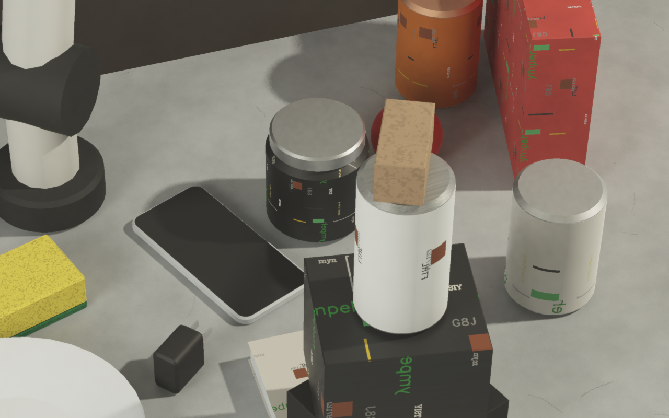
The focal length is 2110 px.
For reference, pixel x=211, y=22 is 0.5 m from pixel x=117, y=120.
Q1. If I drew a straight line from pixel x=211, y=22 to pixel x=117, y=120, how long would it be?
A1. 0.5 m

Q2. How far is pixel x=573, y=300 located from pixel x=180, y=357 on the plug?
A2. Straight line: 0.34 m.

